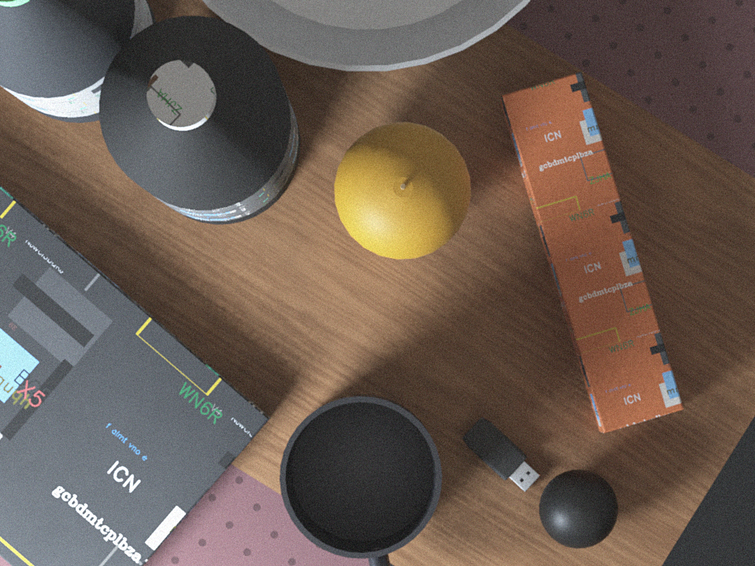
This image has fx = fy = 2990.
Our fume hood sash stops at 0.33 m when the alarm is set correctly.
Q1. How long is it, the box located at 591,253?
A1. 0.19 m

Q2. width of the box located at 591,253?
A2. 0.05 m

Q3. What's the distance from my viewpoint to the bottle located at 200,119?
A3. 1.33 m

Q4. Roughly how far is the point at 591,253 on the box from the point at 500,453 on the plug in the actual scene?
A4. 0.12 m

